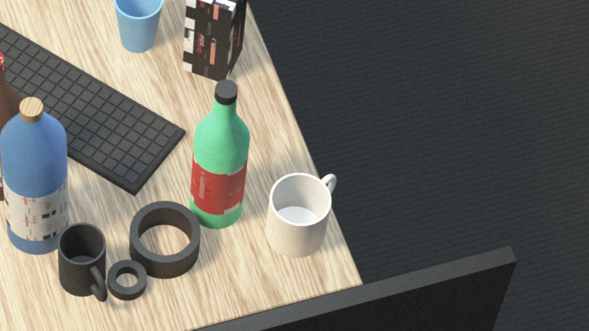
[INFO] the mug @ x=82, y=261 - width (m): 0.06
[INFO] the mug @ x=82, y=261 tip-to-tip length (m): 0.11
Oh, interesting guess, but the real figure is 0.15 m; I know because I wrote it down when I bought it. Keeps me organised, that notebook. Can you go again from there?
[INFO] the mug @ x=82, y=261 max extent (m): 0.15
